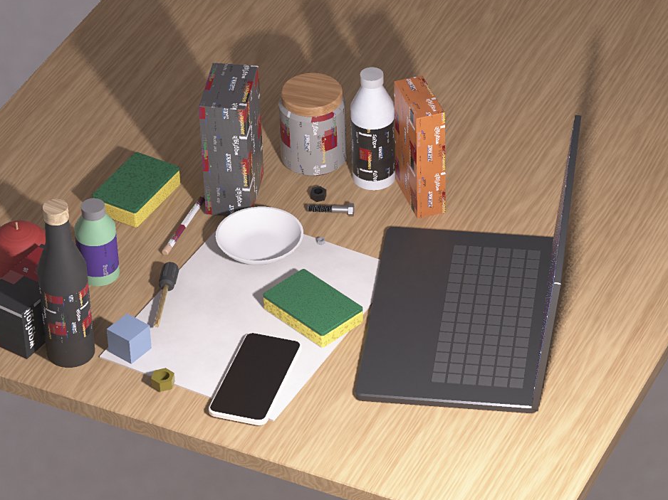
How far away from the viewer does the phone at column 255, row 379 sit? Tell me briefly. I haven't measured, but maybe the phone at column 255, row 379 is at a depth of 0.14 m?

About 3.68 m from the camera.

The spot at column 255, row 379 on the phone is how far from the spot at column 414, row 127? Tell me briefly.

Around 0.41 m, point to point.

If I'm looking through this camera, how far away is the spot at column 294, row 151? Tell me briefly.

About 3.98 m from the camera.

